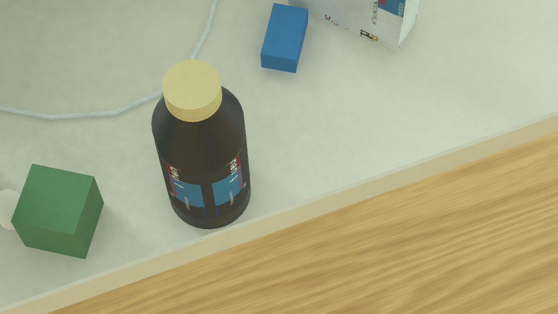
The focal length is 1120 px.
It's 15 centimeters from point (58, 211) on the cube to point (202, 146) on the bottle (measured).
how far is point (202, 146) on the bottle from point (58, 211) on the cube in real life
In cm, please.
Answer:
15 centimeters
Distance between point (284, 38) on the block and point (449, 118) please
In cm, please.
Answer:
16.2 centimeters
